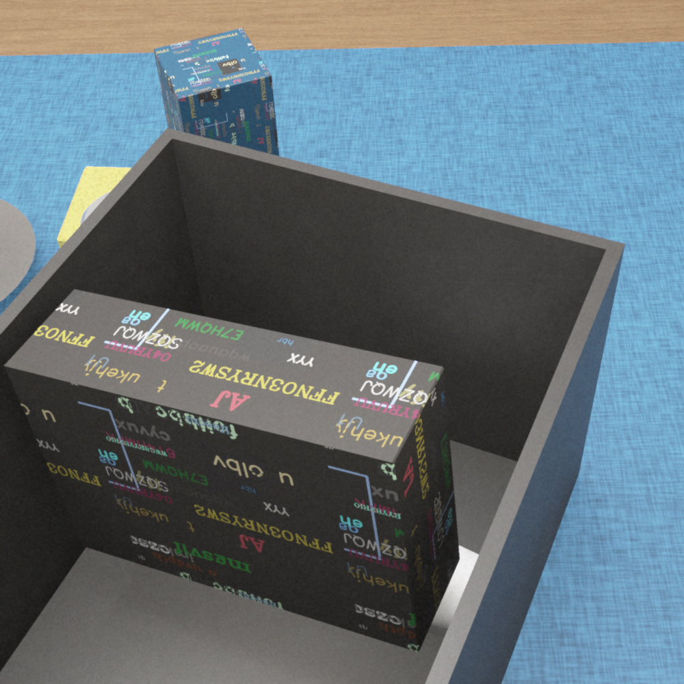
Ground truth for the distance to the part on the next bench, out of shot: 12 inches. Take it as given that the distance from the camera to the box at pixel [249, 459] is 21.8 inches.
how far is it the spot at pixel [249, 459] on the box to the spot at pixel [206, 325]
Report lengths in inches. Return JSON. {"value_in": 3.3}
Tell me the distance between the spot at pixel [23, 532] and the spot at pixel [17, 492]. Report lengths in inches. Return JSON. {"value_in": 1.3}
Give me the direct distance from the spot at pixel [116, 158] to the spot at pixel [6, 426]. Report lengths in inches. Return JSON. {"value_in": 19}
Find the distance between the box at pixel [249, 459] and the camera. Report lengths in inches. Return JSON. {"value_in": 21.8}
